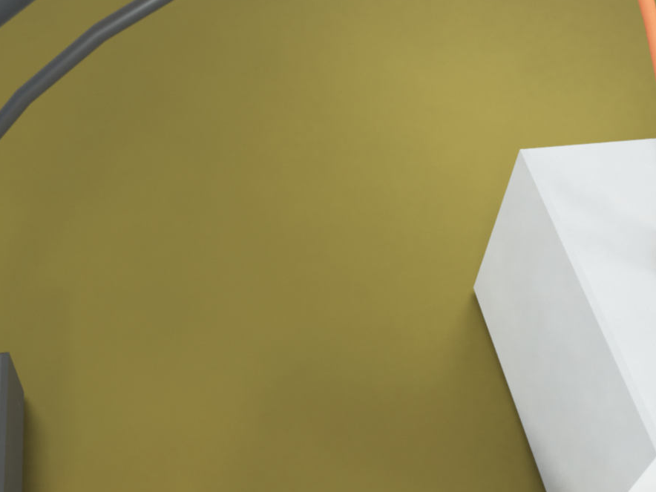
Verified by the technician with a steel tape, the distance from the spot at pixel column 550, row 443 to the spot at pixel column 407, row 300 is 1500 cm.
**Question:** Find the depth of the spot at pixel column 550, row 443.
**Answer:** about 33.3 cm

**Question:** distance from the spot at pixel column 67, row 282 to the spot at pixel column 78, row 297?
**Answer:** about 1 cm

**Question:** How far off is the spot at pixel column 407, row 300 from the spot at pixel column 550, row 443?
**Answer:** 1500 cm can't be right. It looks like about 9.5 cm.

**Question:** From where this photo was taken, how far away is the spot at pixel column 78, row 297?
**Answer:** about 38.5 cm

